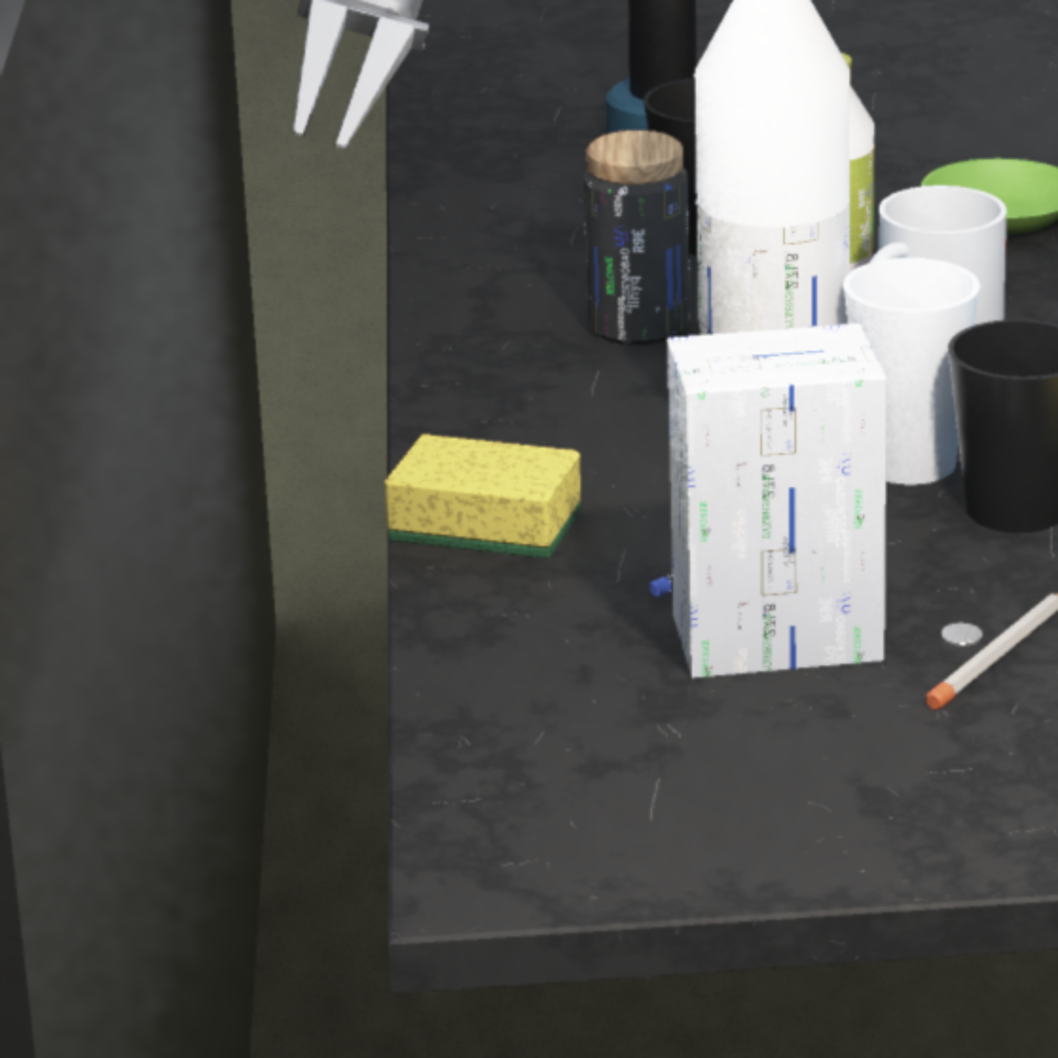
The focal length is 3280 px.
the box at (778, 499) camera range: 1.67 m
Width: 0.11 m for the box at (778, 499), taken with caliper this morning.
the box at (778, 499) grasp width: 0.11 m
